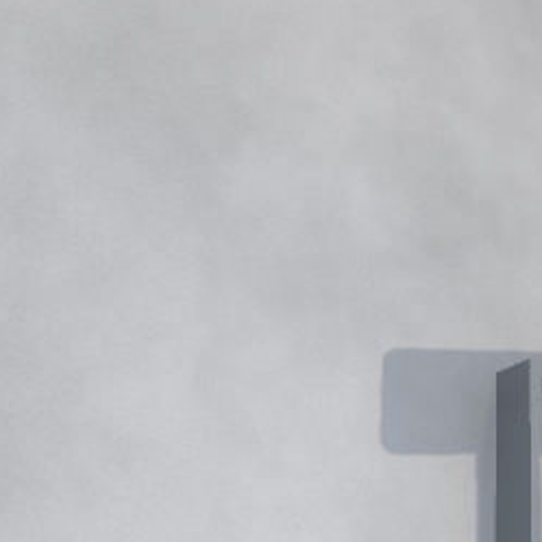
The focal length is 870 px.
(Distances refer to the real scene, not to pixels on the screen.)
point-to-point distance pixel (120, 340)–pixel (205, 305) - 2.4 cm
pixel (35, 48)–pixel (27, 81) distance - 1 cm
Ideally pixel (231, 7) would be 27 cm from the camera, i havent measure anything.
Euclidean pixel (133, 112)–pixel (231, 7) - 4.7 cm
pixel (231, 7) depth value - 25.1 cm
